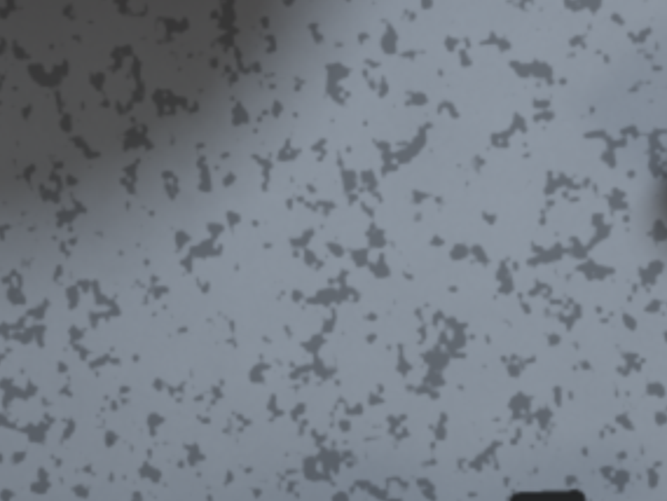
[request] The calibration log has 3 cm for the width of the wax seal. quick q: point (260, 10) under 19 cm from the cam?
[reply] yes
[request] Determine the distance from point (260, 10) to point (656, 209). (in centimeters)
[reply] I'd say 7 cm.
